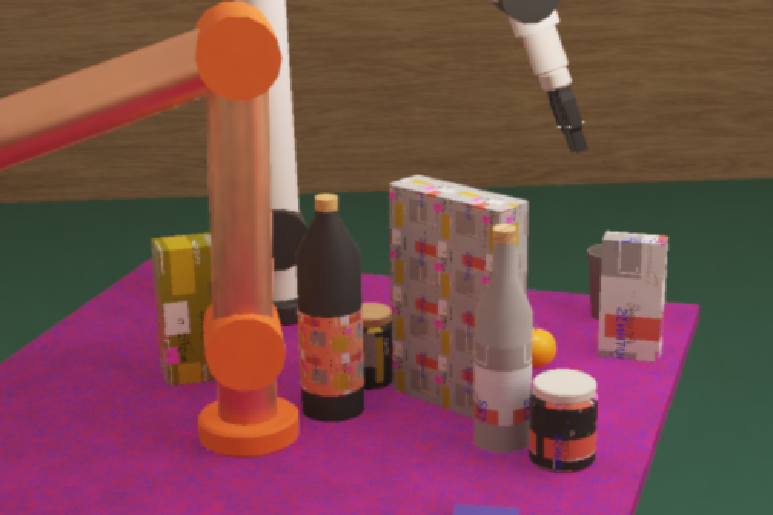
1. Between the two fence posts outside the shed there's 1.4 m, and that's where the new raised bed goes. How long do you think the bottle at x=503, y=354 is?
0.31 m.
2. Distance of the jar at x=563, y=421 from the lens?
1.87 m.
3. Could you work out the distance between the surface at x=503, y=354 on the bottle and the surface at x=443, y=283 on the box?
0.17 m.
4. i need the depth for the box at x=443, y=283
2.02 m.
